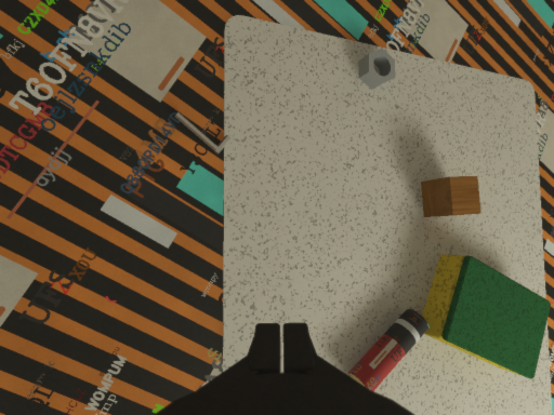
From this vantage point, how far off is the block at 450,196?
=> Roughly 29.6 cm
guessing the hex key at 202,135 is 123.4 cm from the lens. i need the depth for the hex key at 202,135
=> Roughly 25 cm
